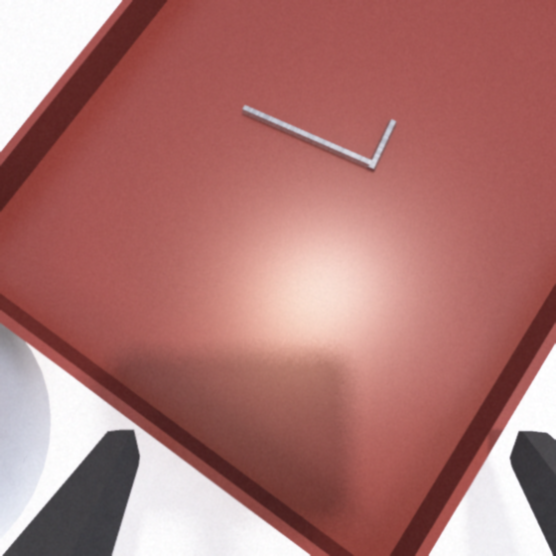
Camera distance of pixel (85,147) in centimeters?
roughly 15.2cm
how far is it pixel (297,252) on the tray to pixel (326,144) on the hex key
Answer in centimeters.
roughly 3.8cm
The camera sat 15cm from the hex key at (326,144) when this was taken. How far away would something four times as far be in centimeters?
60cm
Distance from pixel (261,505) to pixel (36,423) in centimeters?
roughly 7.6cm
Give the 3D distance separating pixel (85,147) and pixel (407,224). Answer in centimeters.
roughly 11.8cm
